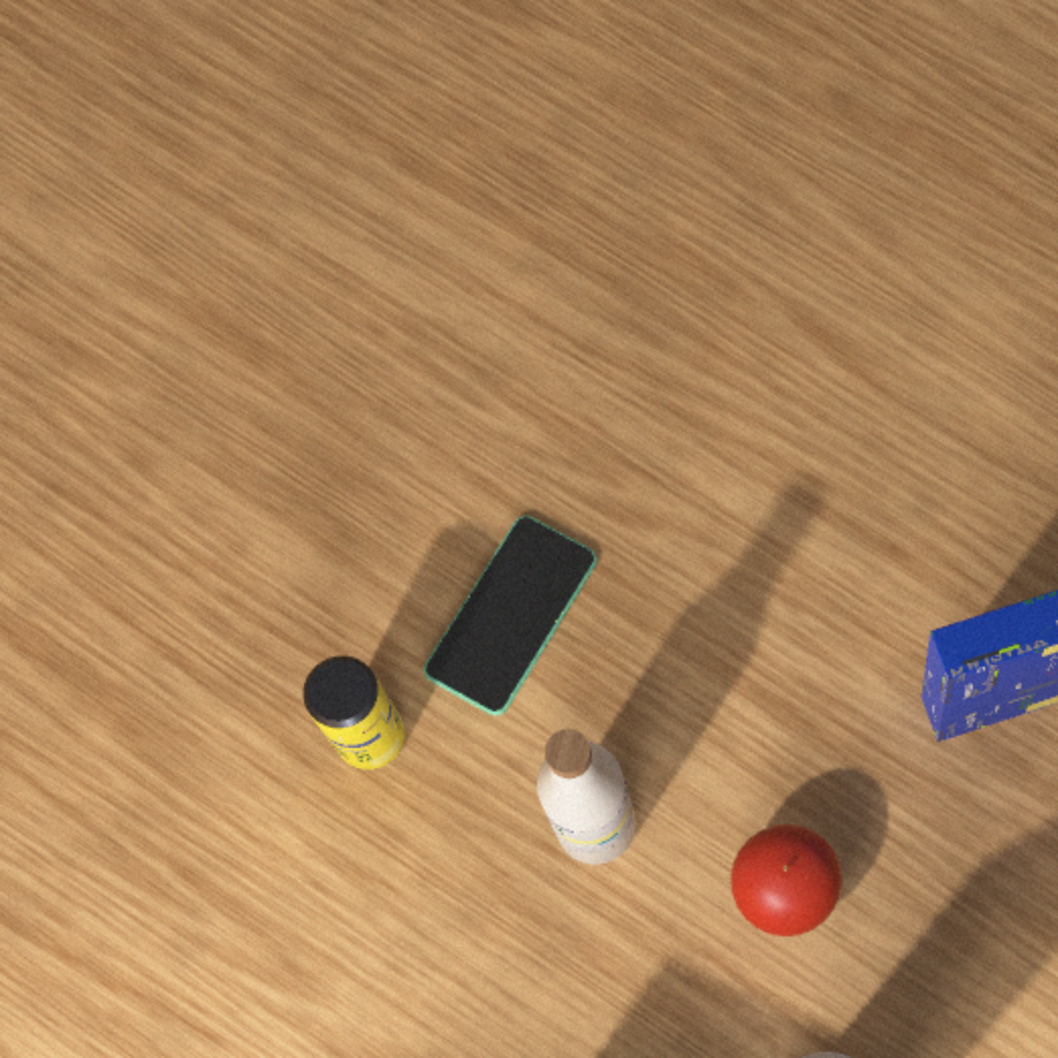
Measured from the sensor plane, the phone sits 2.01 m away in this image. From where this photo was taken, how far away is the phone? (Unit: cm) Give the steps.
Distance = 201.0 cm, as given
There's nothing to calculate: the depth is 201.0 cm.
